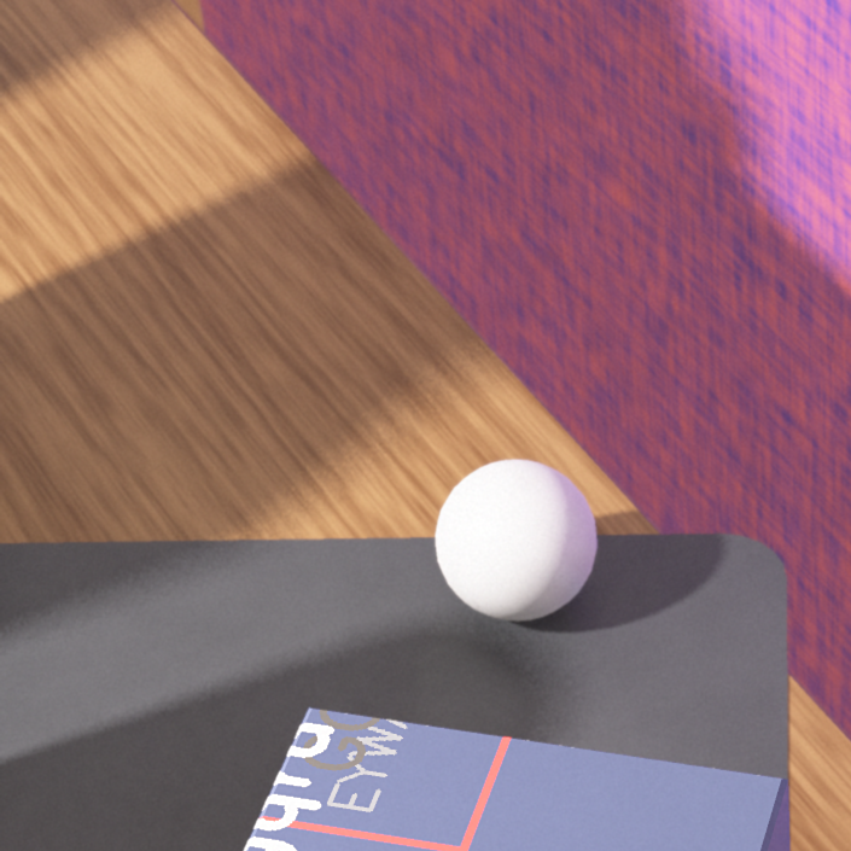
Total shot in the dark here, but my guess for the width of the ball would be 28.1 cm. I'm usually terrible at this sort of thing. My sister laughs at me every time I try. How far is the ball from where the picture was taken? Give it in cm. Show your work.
True size ≈ 3.9 cm
Opposite edges: (460, 596), (572, 484)
Size in pixels = √((572 − 460)² + (596 − 484)²) = 158 px
Focal length ≈ 3150 px
Depth = focal length × true size ÷ size in pixels = 3150 × 3.9 ÷ 158 = 77.8 cm
